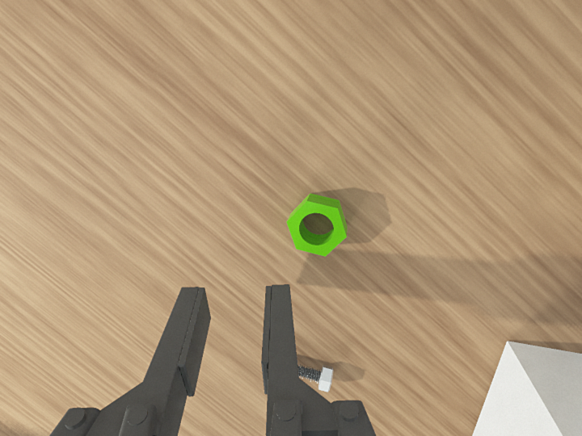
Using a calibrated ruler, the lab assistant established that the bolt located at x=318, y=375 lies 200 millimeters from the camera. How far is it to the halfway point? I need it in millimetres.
100 millimeters.
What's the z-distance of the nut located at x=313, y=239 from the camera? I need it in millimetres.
About 173 millimeters.
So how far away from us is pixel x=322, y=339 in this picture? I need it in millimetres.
About 201 millimeters.
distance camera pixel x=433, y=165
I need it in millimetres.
About 159 millimeters.
